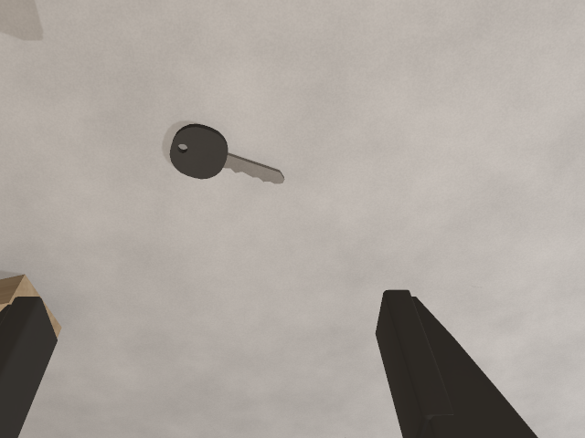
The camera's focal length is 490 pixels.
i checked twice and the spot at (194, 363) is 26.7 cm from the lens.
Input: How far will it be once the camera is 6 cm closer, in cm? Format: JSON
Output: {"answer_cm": 20.7}
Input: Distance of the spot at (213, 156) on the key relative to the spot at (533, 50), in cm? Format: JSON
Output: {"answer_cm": 12.6}
